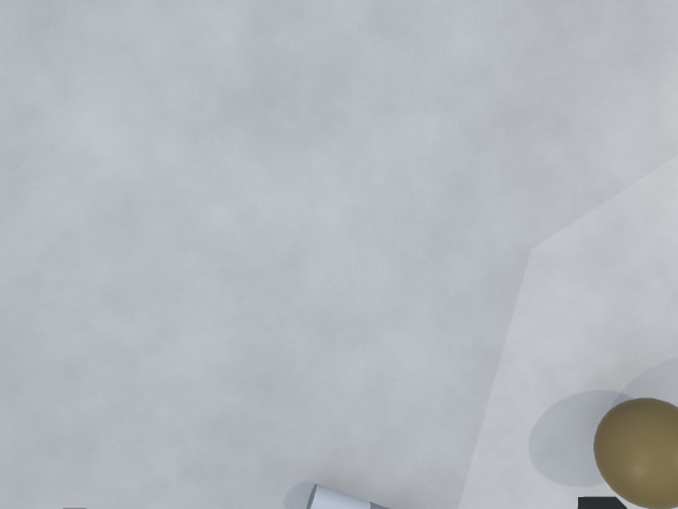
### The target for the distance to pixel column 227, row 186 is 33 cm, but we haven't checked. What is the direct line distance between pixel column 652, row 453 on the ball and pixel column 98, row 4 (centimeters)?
~36.1 cm

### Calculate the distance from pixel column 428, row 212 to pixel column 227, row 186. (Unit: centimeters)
~11 cm

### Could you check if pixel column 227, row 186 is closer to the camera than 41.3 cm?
yes

